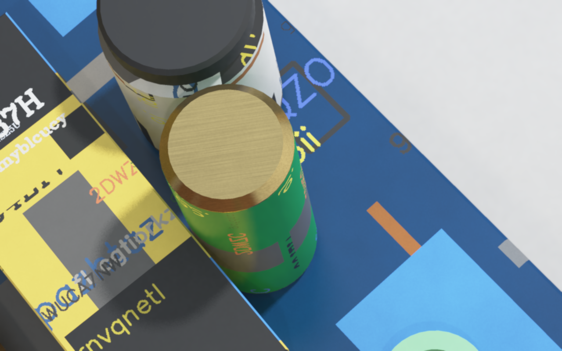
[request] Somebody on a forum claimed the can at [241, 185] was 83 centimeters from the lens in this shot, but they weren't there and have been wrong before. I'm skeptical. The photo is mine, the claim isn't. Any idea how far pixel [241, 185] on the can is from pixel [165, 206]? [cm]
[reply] It's about 7.1 centimetres.
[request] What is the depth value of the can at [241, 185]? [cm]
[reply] Around 66.8 centimetres.
